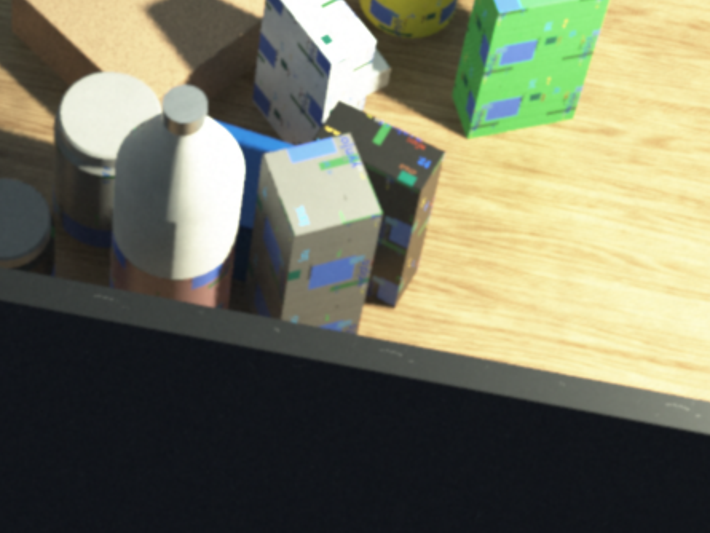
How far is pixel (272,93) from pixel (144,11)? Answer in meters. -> roughly 0.12 m
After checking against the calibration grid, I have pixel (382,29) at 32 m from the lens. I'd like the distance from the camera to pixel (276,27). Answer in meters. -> roughly 2.11 m
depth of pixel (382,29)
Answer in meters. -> It looks closer to 2.26 m, so I'd double-check that 32 m.
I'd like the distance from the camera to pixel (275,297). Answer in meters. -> roughly 2.03 m
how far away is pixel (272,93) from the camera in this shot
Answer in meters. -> roughly 2.18 m
